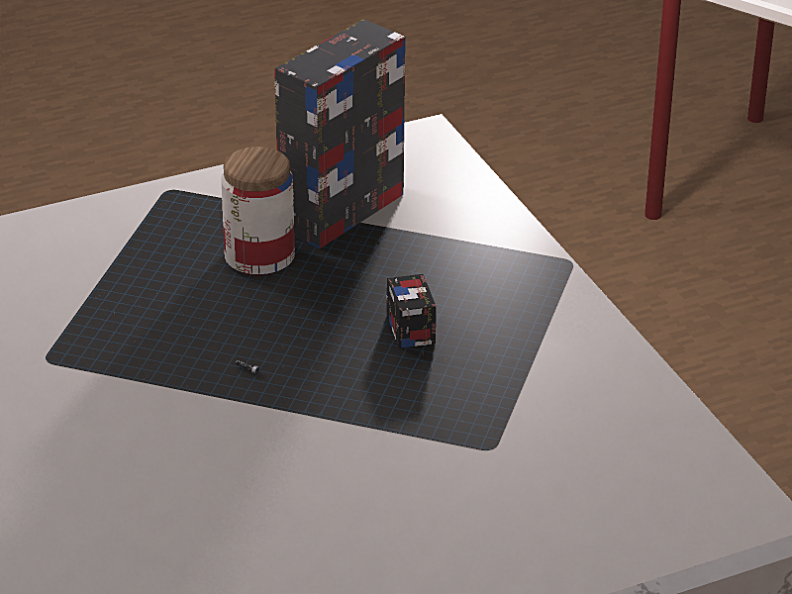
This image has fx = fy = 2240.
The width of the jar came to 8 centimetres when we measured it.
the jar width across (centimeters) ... 8
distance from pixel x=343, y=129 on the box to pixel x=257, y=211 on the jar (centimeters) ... 14
